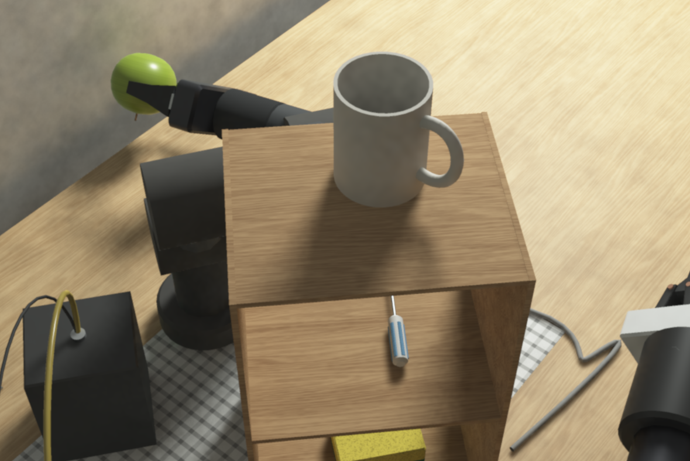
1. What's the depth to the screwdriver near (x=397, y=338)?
96.4 cm
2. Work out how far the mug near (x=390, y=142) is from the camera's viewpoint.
78.5 cm
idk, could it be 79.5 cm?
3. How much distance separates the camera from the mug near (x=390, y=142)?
78.5 cm
